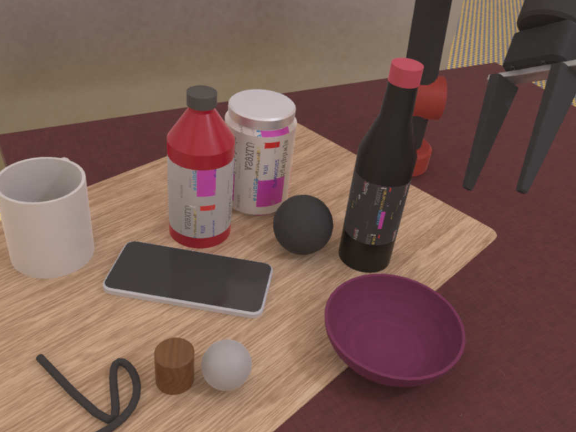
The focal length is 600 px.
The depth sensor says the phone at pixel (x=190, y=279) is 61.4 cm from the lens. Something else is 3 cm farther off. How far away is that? 64.4 cm
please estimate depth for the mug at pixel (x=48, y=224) 57.1 cm
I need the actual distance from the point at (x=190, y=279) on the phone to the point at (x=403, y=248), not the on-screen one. 25.2 cm
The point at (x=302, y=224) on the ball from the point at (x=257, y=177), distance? 9.1 cm
